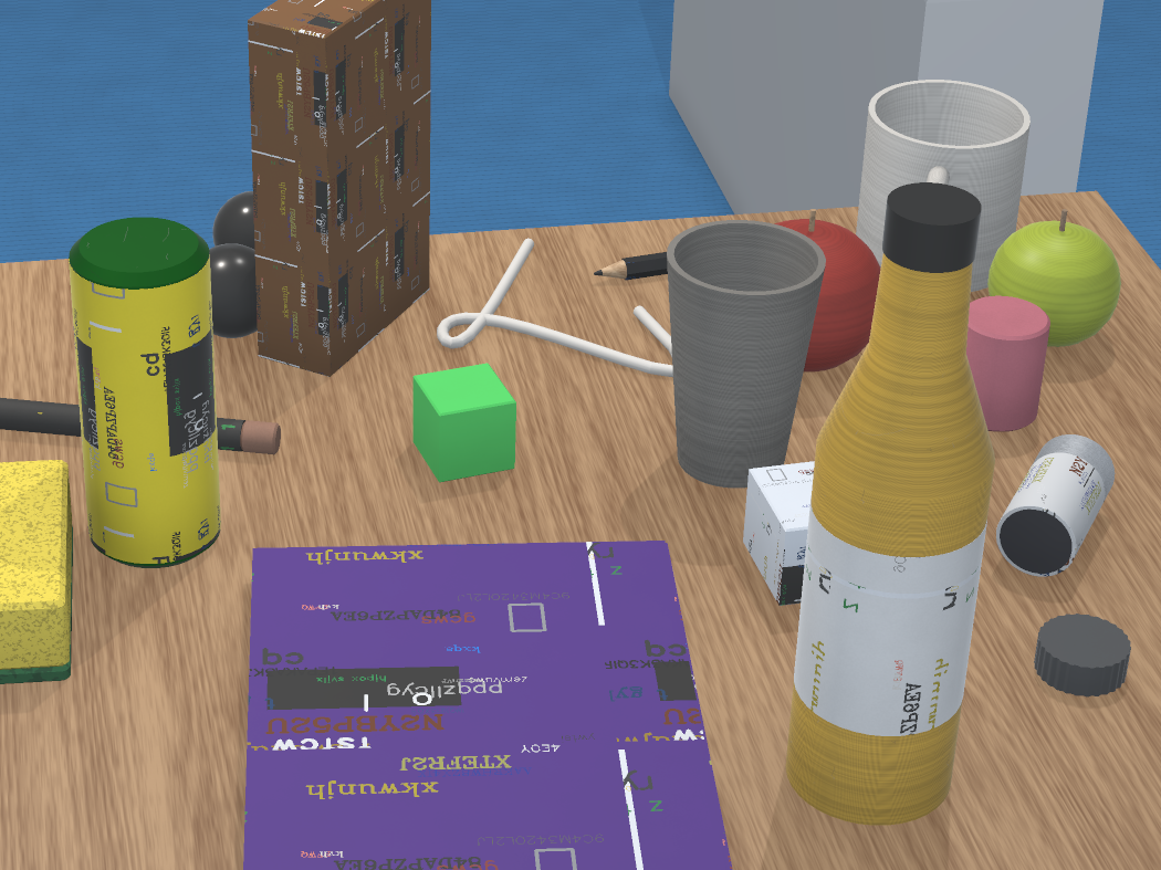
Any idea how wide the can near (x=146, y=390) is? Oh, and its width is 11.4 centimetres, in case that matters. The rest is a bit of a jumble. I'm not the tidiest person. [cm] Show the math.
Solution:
True span = 11.4 cm, as given
No estimate is needed, so the answer is 11.4 cm.
